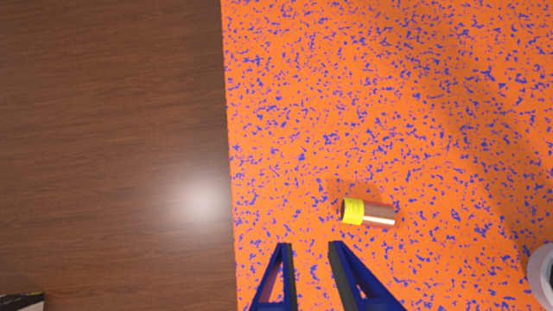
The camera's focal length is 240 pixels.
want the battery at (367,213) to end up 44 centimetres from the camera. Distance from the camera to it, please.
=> 29.6 centimetres.
